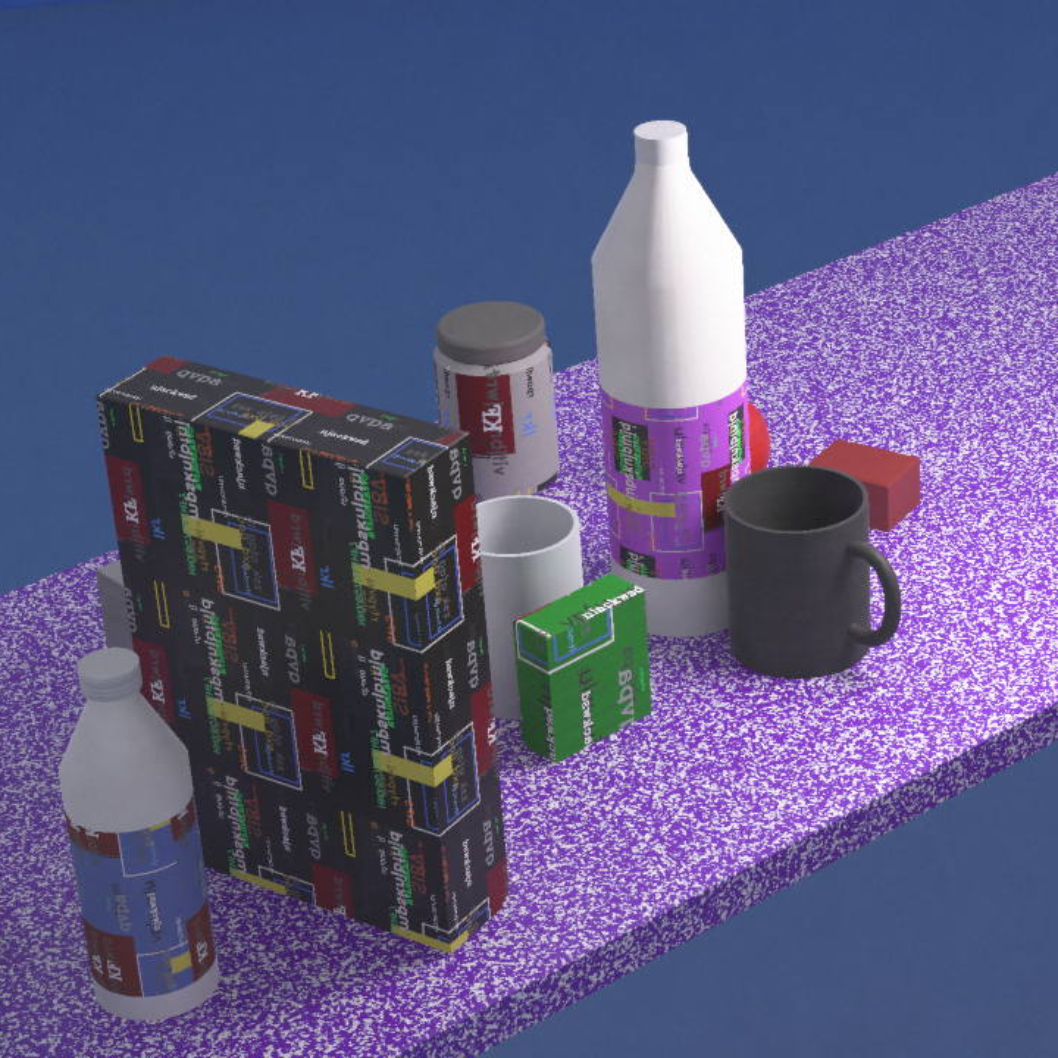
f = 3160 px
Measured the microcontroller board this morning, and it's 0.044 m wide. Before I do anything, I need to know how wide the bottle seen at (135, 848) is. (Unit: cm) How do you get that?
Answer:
Depth ≈ 157.0 cm
Edge pixels: (69, 843), (196, 824)
Apparent span = sqrt((196 - 69)^2 + (843 - 824)^2) = 128 px
Actual span = depth * apparent span / focal length = 157.0 * 128 / 3160 = 6.4 cm
